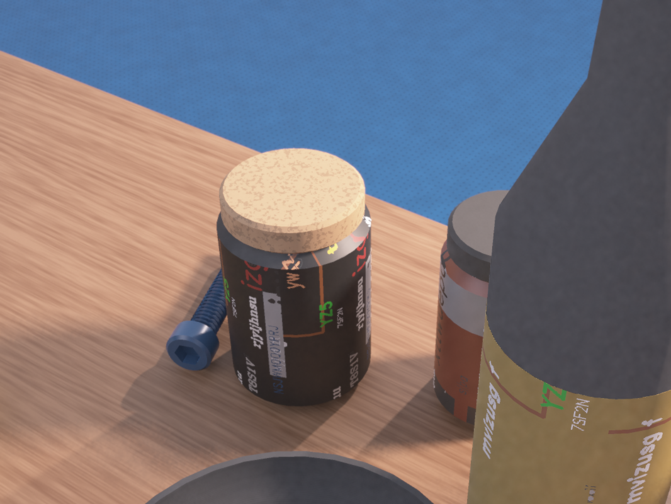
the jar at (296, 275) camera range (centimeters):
44.3
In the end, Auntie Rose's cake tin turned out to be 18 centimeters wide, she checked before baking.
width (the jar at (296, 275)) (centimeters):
6.9
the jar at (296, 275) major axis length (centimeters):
12.6
